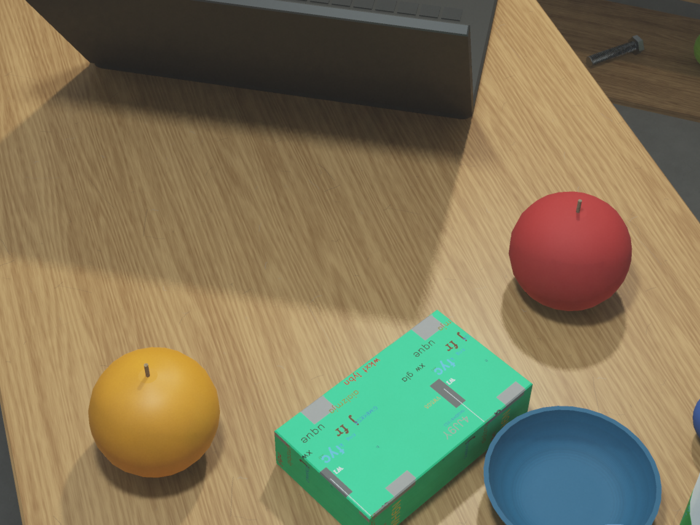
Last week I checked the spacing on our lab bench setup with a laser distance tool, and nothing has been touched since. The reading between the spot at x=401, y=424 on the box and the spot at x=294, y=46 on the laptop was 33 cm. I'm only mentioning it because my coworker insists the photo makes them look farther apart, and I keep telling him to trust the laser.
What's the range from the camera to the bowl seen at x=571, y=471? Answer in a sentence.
Measured from the camera, the bowl seen at x=571, y=471 is 87.5 cm away.
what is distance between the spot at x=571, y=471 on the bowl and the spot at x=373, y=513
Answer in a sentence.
The spot at x=571, y=471 on the bowl and the spot at x=373, y=513 are 15.5 cm apart.
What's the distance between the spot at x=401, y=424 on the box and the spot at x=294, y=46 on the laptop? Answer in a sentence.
Measured in 3D, the distance from the spot at x=401, y=424 on the box to the spot at x=294, y=46 on the laptop is 33 cm.
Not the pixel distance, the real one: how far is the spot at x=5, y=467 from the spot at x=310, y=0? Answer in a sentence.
The straight-line distance between the spot at x=5, y=467 and the spot at x=310, y=0 is 109.6 cm.
